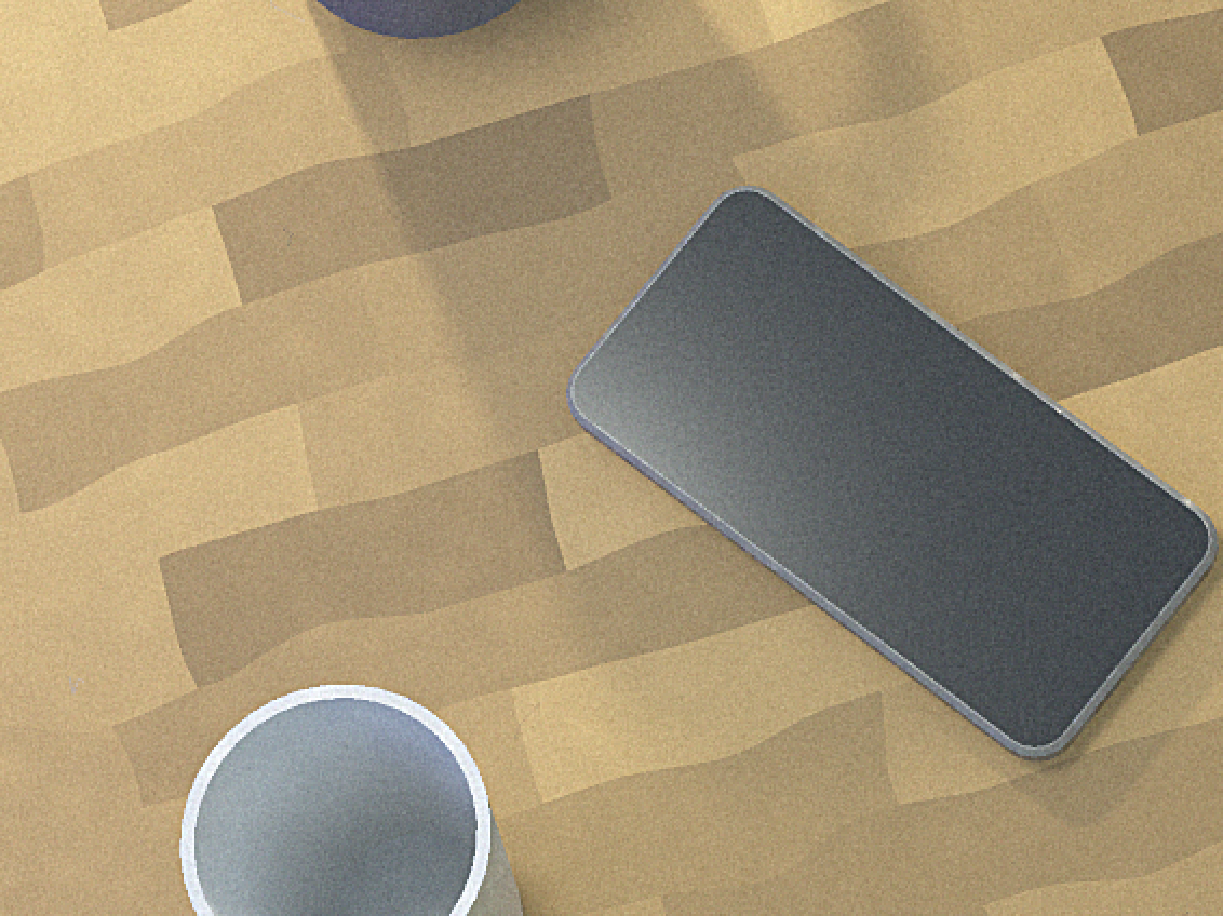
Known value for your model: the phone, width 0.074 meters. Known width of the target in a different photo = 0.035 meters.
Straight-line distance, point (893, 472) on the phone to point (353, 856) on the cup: 0.158 meters.
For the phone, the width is 0.074 meters.
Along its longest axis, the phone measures 0.153 meters.
